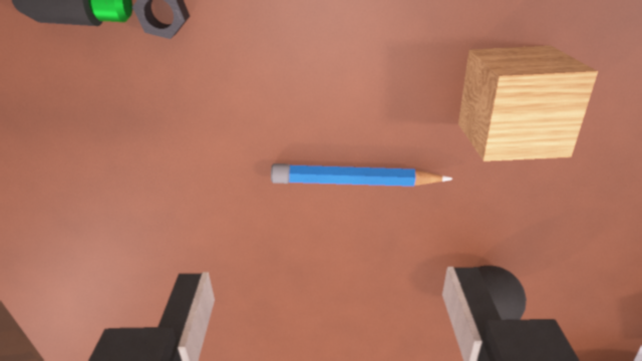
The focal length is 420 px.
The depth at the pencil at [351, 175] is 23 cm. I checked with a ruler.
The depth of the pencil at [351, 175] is 23 cm.
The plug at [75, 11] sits 17.4 cm from the camera.
